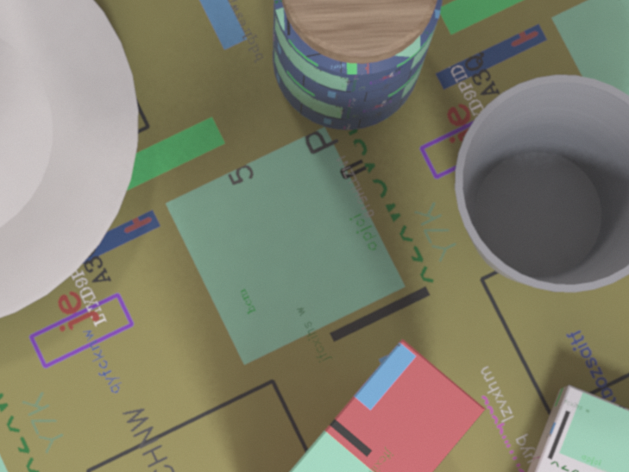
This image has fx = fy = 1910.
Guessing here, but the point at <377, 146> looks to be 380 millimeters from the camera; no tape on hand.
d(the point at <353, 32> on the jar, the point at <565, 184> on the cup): 167 millimeters
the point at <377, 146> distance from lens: 866 millimeters
